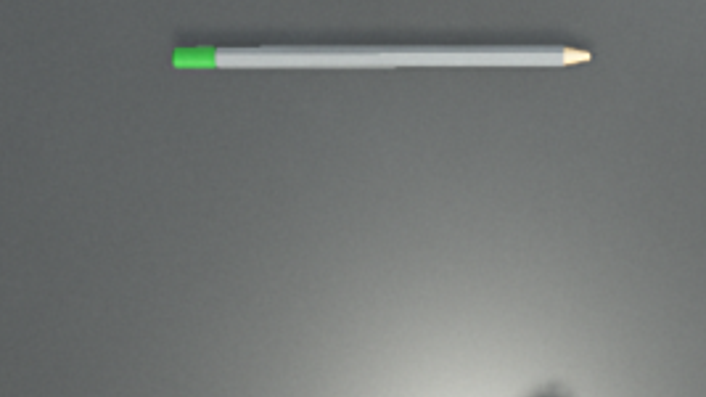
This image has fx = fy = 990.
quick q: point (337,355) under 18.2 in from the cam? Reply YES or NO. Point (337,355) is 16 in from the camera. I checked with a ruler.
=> YES
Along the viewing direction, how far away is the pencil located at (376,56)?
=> 14 in
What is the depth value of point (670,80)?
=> 14.1 in
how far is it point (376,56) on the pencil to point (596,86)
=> 3.3 in
